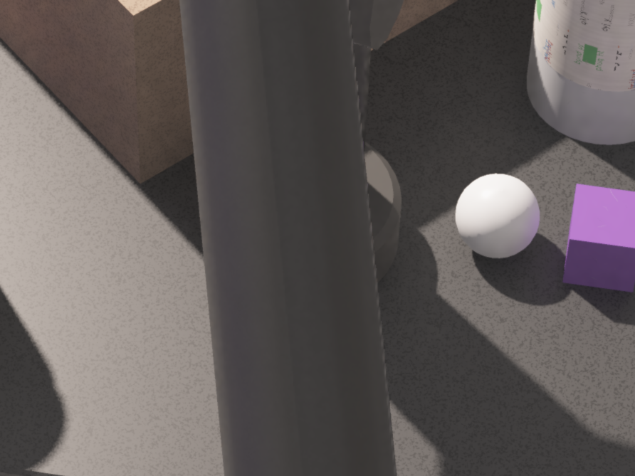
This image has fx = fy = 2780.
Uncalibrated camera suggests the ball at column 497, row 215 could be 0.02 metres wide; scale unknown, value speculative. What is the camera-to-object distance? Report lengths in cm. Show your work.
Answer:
Physical span ≈ 3.9 cm
Endpoints: (455, 216), (539, 216)
Apparent span = 539 - 455 = 84 px
Depth = focal length × physical span / apparent span = 2780 × 3.9 / 84 = 129.1 cm
